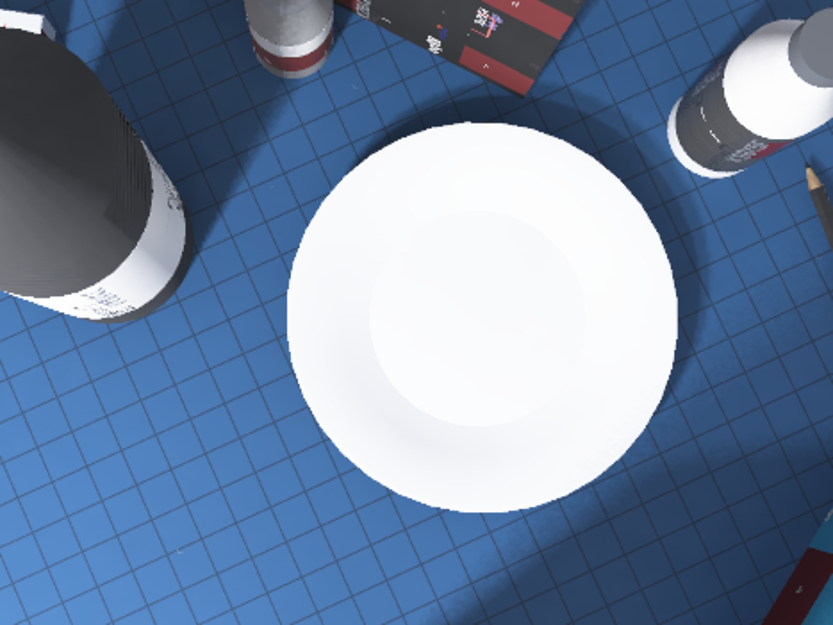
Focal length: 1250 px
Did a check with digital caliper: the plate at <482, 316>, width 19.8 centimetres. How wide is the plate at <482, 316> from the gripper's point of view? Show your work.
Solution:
True size = 19.8 cm (from the question)
There's nothing to calculate: the width is 19.8 cm.
